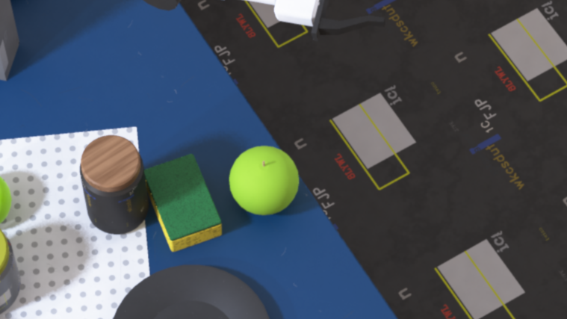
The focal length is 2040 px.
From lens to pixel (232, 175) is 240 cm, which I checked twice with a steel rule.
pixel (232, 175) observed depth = 240 cm
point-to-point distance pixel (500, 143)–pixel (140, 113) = 85 cm
